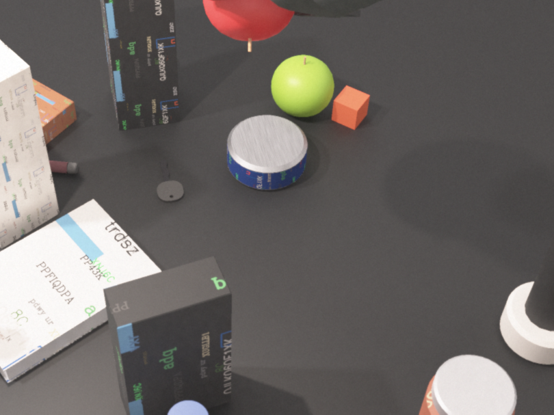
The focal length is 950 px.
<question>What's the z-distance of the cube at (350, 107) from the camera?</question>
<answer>104.7 cm</answer>
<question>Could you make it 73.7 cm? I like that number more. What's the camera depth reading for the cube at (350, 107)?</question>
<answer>104.7 cm</answer>
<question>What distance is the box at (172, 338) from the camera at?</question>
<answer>73.4 cm</answer>
